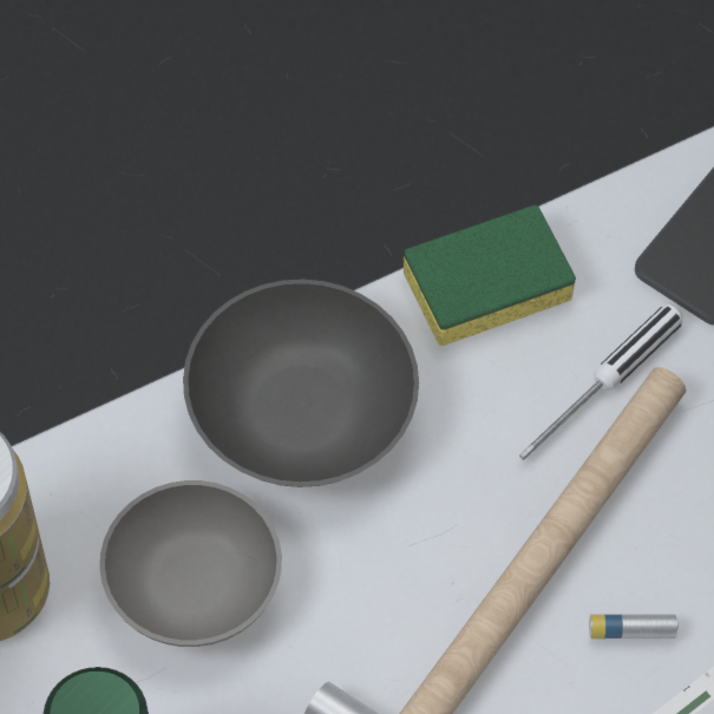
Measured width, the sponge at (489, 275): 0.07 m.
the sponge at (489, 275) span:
0.1 m
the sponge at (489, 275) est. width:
0.07 m
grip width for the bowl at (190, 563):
0.11 m
